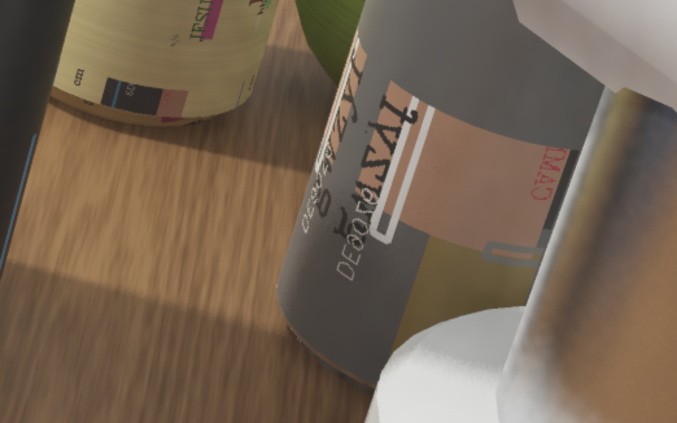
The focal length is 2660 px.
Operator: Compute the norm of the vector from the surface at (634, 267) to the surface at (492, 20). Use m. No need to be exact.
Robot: 0.08 m.
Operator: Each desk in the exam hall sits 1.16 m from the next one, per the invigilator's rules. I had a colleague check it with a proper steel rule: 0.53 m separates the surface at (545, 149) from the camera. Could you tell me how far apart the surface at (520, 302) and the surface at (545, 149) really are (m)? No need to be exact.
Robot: 0.04 m.
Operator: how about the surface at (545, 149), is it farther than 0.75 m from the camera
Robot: No.
